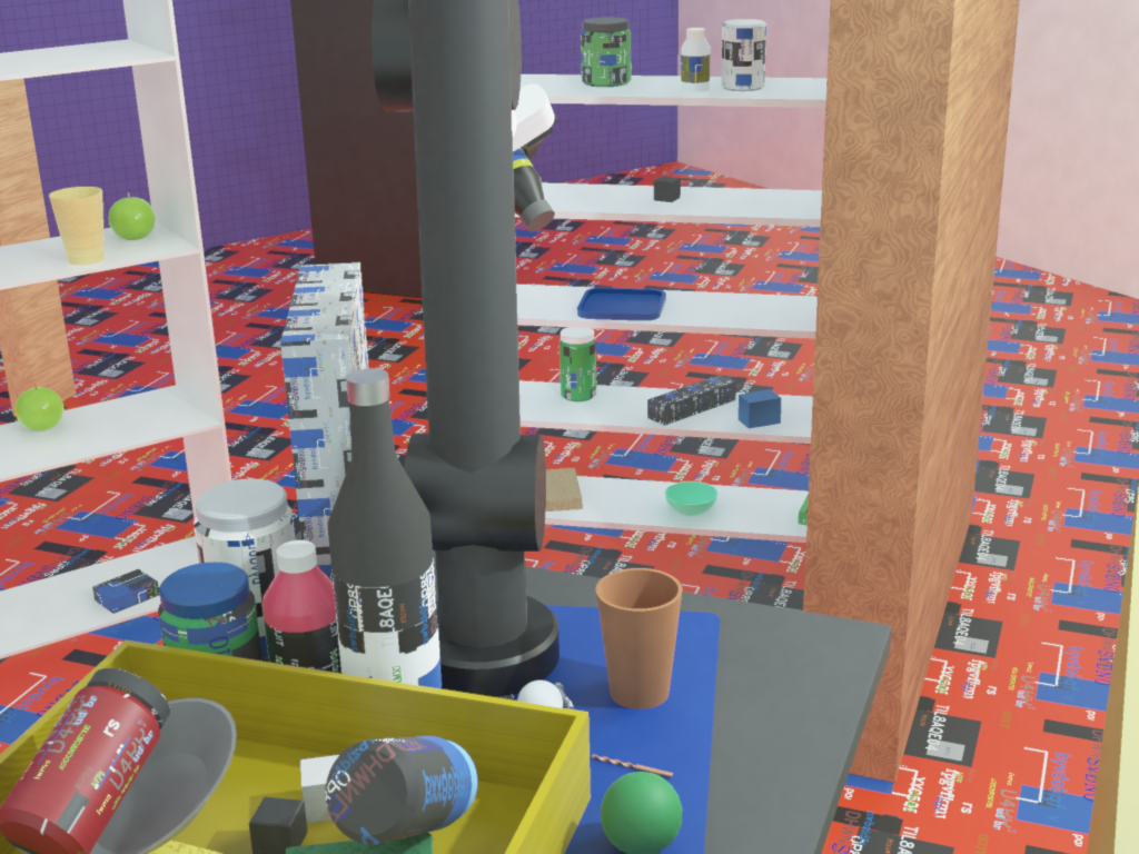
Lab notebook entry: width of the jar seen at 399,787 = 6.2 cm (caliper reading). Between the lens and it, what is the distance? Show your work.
Physical size ≈ 6.2 cm (given)
Edge pixels: (397, 739), (404, 837)
Size in the image = √((404 − 397)² + (837 − 739)²) = 98 px
Focal length ≈ 1490 px
Distance from the camera = focal length × physical size / size in the image = 1490 × 6.2 / 98 = 94.3 cm
